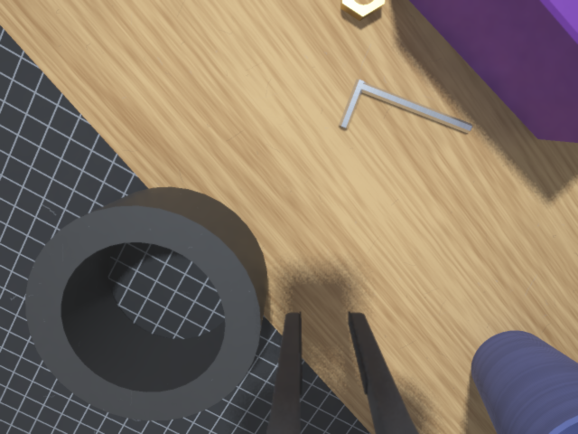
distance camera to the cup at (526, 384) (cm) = 19.1
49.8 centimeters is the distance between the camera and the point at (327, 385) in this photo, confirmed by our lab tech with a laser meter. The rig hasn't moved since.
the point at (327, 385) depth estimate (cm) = 49.8
